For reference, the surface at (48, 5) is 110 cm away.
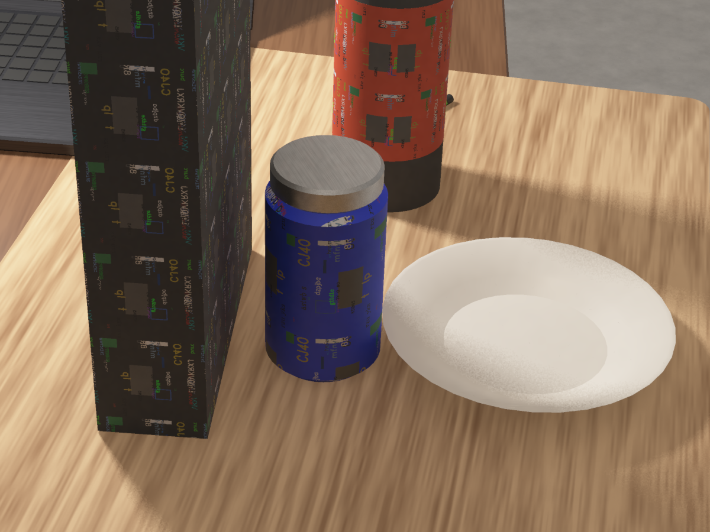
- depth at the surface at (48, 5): 110 cm
